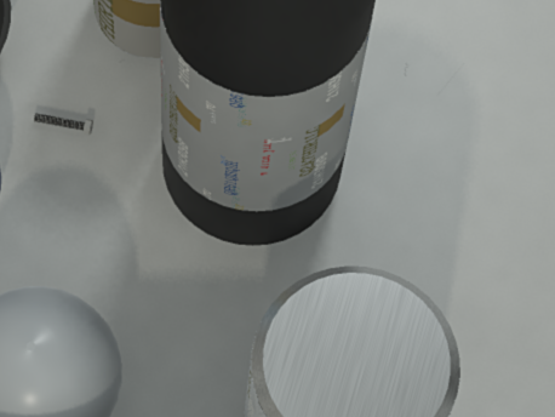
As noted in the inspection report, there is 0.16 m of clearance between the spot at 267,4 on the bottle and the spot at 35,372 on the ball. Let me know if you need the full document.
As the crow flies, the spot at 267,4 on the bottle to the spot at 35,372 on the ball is 0.16 m.
